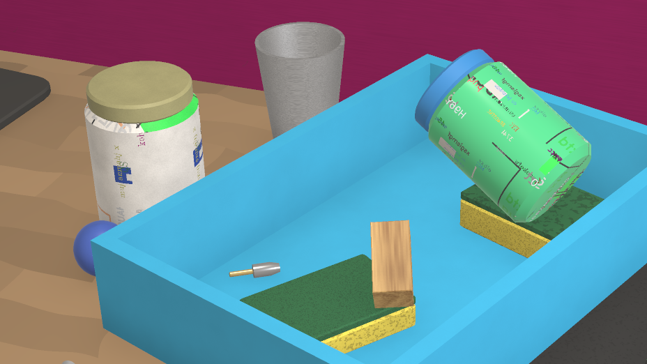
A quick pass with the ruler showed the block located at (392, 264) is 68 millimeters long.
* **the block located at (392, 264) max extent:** 68 millimeters
